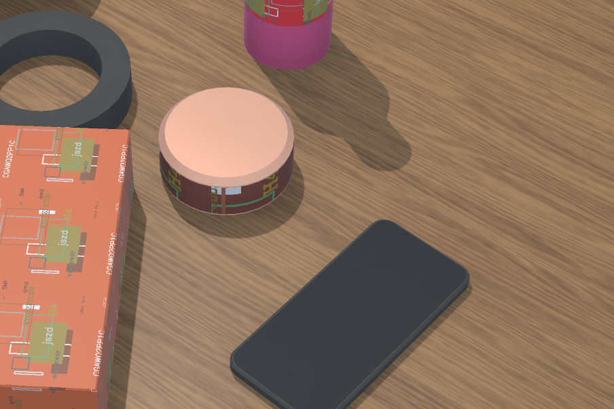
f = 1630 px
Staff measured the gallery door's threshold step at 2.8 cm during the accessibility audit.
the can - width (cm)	8.3
